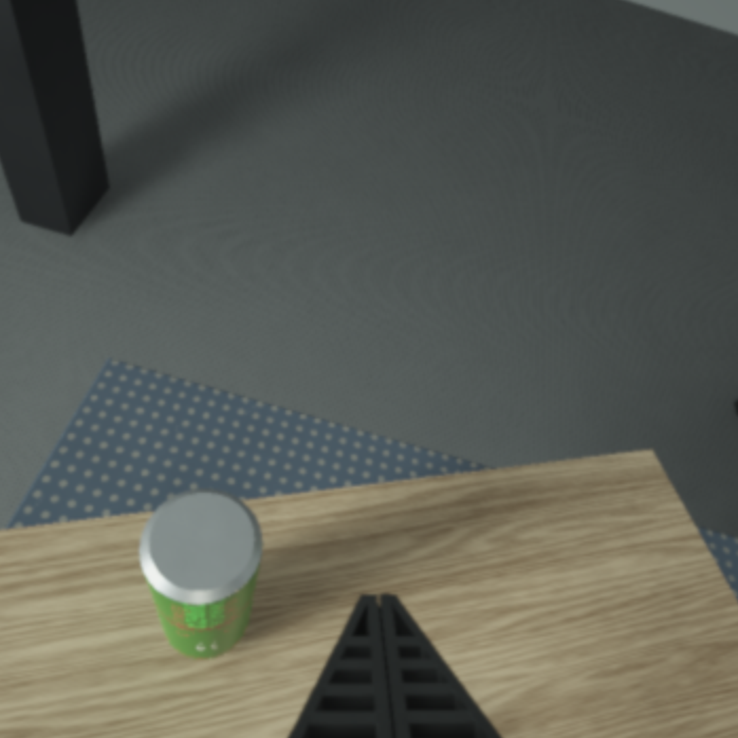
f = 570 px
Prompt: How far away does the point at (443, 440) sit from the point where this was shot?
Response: 57.5 inches.

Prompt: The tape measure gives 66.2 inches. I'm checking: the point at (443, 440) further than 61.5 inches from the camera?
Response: Yep.

